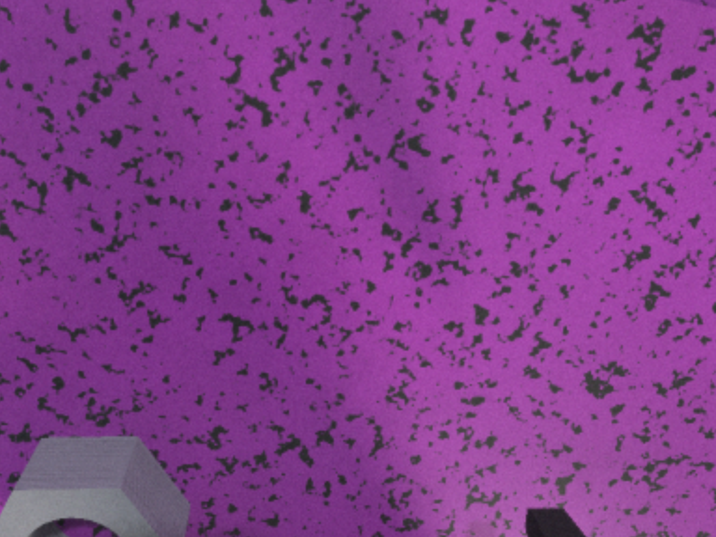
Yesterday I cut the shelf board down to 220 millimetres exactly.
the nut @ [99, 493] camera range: 129 millimetres.
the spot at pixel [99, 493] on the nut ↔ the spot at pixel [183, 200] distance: 53 millimetres.
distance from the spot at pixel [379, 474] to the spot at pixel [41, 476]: 64 millimetres.
